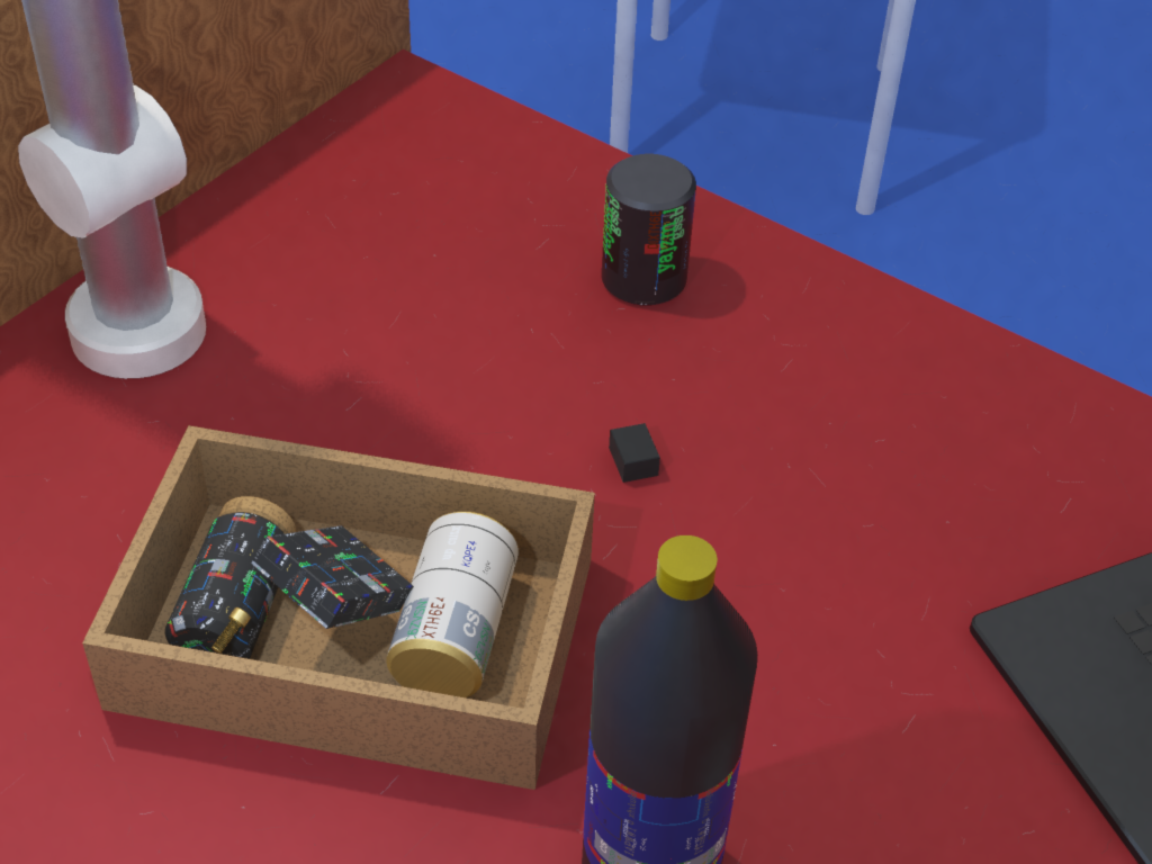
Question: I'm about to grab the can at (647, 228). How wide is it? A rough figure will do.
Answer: 7 centimetres

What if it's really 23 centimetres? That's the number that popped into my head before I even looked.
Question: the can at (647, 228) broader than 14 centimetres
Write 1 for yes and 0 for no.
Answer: 0

